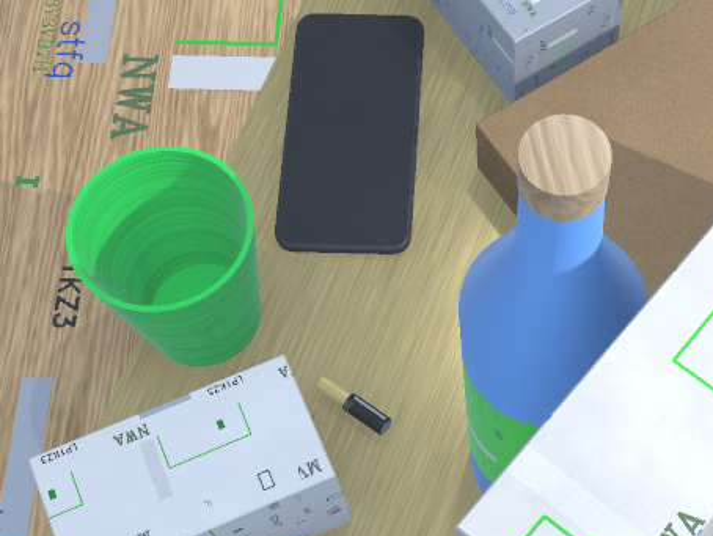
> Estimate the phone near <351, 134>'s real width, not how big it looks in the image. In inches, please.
3 inches
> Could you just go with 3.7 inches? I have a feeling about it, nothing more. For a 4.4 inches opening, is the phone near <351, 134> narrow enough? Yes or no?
yes
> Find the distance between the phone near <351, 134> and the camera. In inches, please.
30.2 inches
